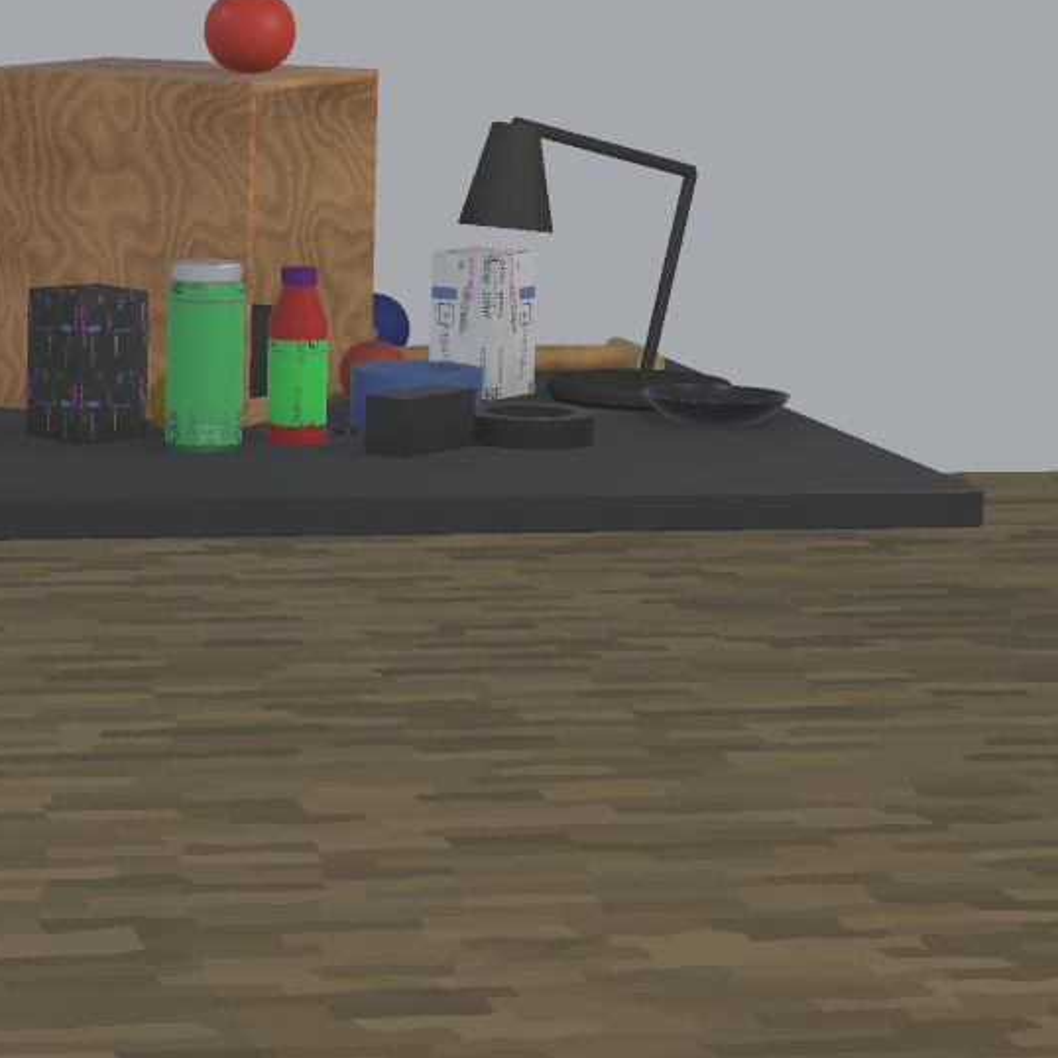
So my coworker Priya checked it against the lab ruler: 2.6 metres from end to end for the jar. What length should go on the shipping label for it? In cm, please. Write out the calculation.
2.6 metres can't be right, so I'll go by the picture.
Depth ≈ 347.5 cm
Endpoints: (203, 451), (206, 260)
Apparent span = √((206 − 203)² + (451 − 260)²) = 191 px
Focal length ≈ 4350 px
Real span = depth × apparent span ÷ focal length = 347.5 × 191 ÷ 4350 = 15.3 cm
